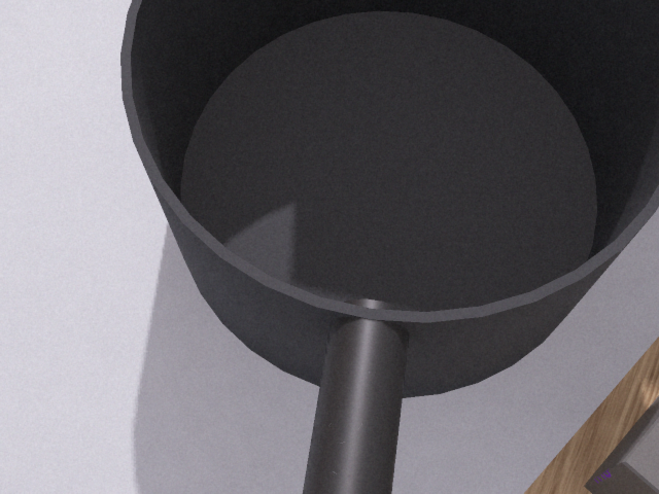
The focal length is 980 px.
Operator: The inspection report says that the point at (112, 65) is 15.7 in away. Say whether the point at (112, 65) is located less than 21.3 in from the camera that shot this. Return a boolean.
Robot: True
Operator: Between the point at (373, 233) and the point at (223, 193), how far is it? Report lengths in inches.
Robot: 2.3 in
